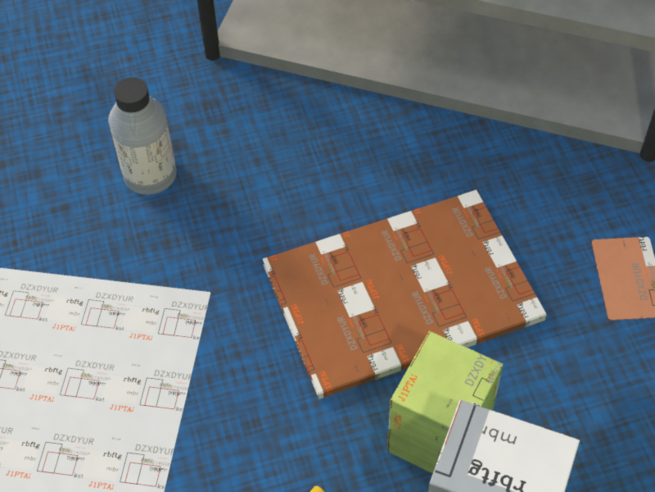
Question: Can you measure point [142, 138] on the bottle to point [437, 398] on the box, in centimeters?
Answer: 36.7 centimetres.

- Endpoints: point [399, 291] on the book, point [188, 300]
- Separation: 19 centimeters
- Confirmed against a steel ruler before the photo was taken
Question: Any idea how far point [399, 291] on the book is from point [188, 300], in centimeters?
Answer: 19 centimetres.

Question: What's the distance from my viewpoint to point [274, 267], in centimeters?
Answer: 106.2 centimetres.

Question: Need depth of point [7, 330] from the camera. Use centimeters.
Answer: 104.2 centimetres.

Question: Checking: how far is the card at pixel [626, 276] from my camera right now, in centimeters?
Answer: 106.2 centimetres.

